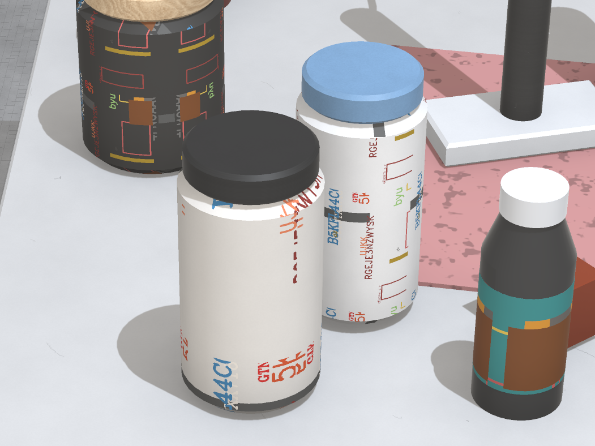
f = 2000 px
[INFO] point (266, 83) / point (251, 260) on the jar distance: 33.5 cm.
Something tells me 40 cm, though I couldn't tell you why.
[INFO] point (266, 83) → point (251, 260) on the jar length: 33.5 cm.
